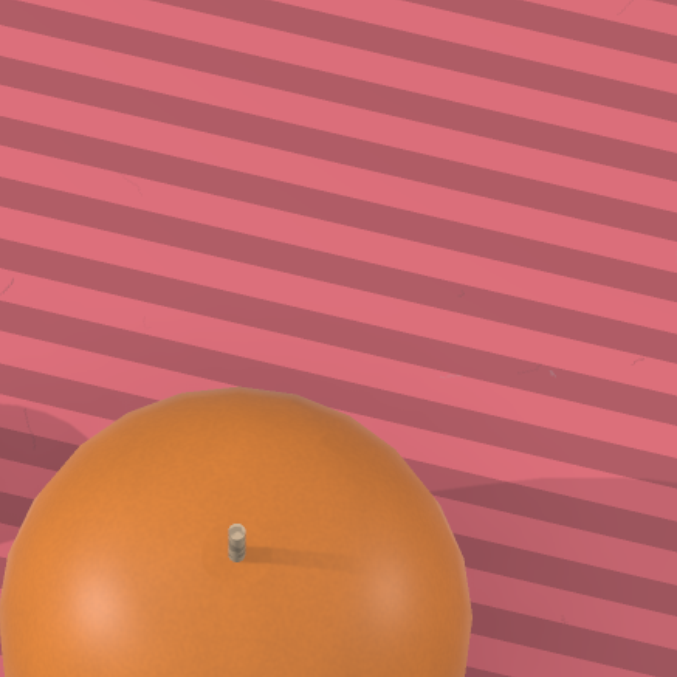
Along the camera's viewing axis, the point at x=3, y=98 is 68.5 cm out.
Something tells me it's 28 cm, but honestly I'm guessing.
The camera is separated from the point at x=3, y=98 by 68.5 cm.
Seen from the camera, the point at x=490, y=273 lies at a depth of 67.6 cm.
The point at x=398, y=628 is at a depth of 59.1 cm.
